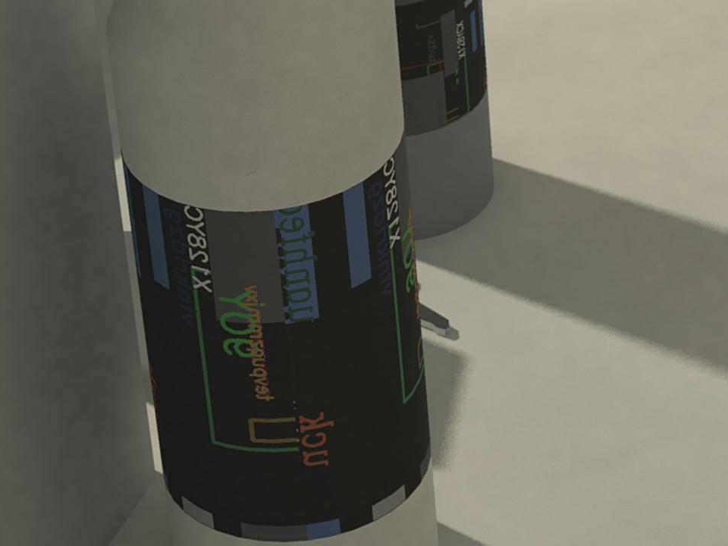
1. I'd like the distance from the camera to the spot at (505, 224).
51.3 inches
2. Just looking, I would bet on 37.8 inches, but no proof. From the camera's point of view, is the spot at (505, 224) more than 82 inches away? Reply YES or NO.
NO
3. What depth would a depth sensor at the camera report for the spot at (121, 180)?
48.8 inches
